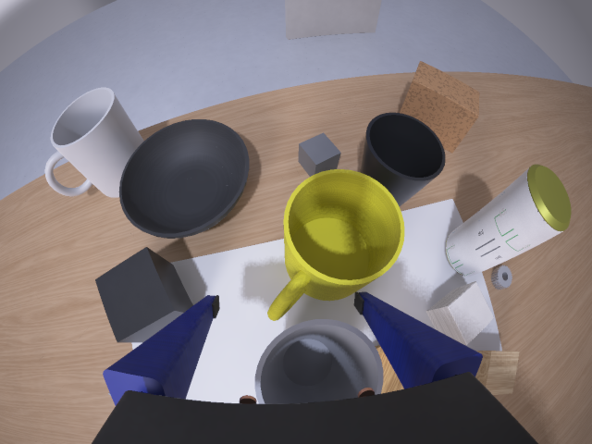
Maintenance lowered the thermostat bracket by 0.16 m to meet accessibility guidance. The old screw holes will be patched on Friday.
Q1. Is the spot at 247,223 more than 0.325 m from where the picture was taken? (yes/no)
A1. no

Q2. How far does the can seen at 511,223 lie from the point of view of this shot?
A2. about 0.156 m

